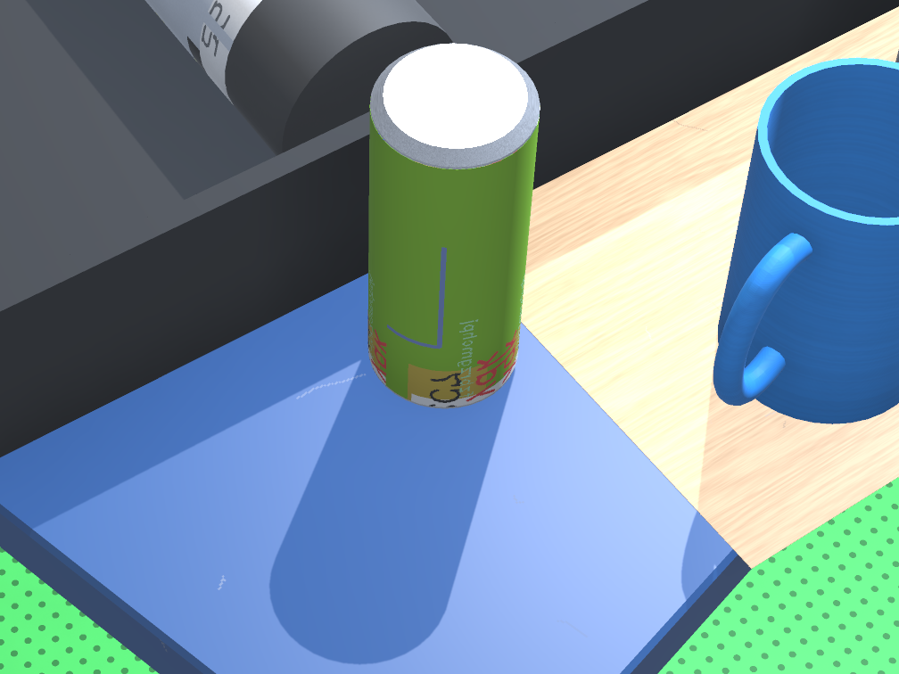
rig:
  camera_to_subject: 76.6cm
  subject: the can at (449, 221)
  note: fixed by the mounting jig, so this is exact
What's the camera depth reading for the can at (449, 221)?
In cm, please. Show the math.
Depth ≈ 76.6 cm (your figure)
So the depth is 76.6 cm.
